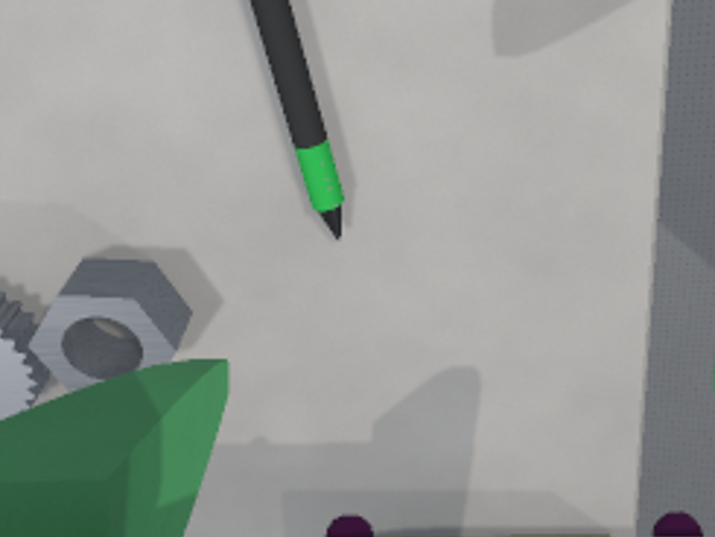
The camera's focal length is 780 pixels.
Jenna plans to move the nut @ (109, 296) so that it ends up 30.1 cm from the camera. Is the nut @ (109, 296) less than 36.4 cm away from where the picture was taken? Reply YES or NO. YES.
